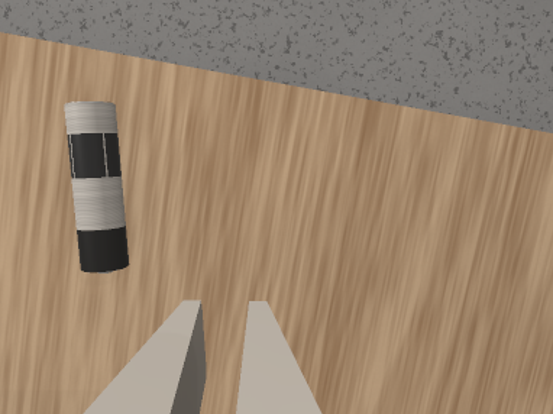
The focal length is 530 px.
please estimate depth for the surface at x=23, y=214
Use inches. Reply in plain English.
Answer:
That's 6.8 inches.
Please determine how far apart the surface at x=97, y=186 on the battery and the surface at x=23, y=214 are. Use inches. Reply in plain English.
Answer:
Straight line: 1.3 inches.
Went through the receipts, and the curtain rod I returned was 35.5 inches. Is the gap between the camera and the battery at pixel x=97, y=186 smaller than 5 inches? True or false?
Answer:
false
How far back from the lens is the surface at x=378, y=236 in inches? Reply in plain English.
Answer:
About 6.8 inches from the camera.
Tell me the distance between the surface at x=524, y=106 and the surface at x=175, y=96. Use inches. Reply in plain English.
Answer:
I get 4.4 inches.
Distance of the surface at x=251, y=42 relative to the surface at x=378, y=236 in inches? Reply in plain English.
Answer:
approx 2.9 inches
